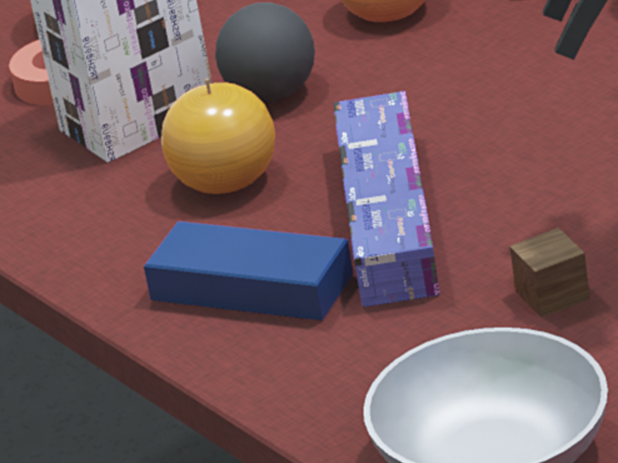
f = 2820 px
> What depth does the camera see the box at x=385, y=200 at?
Looks like 1.69 m.
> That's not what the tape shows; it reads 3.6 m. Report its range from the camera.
That's 3.6 m.
